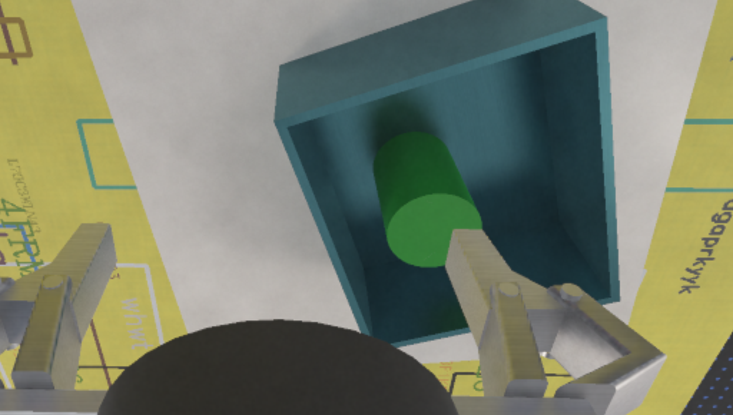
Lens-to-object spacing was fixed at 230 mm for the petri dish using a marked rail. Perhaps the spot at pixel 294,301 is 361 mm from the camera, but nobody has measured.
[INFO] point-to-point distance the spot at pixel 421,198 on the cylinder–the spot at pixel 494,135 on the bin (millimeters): 91
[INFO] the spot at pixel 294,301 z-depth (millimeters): 426
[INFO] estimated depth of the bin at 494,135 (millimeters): 352
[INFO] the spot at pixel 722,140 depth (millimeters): 377
